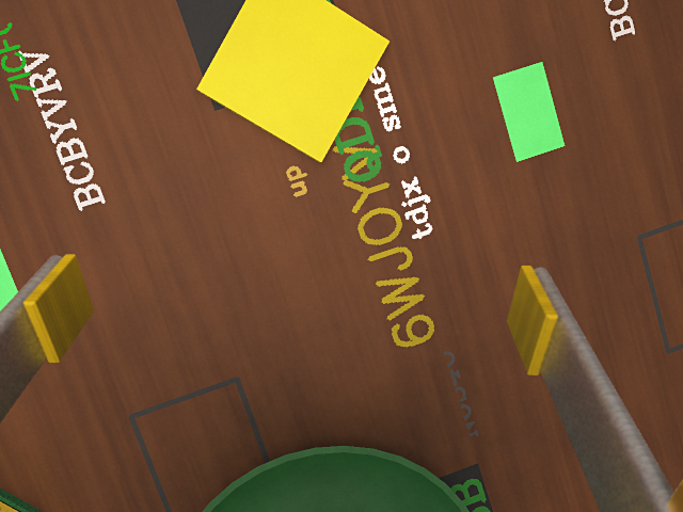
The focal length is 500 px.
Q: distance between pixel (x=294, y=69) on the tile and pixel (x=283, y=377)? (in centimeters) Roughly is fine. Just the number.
14
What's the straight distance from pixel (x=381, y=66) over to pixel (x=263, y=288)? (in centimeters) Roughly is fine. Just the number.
12
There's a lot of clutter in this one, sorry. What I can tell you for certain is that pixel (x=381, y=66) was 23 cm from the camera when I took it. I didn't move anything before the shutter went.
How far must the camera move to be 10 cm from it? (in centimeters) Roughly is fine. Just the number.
13
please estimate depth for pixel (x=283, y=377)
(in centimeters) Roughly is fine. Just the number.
24
